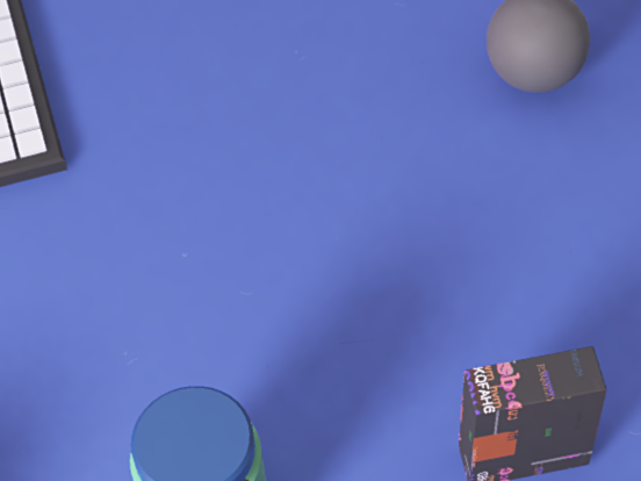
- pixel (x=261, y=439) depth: 0.95 m.
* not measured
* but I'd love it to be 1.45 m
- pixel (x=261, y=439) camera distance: 0.95 m.
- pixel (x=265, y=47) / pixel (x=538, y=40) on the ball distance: 0.19 m.
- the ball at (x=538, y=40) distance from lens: 1.03 m.
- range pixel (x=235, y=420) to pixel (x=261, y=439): 0.13 m.
